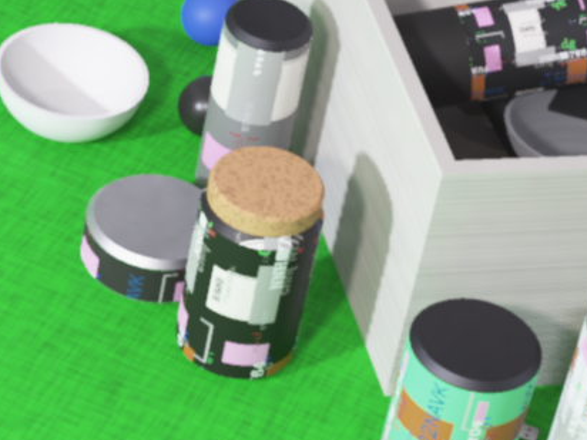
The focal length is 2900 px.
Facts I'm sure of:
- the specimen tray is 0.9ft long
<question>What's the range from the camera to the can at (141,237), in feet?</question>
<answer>~5.6ft</answer>
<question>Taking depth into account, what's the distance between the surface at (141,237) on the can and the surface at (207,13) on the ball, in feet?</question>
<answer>~0.8ft</answer>
